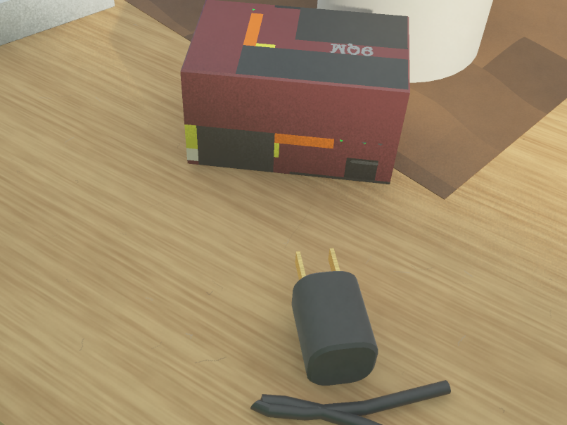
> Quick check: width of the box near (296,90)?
89 mm.
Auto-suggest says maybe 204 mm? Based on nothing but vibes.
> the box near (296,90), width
89 mm.
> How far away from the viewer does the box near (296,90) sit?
272 mm.
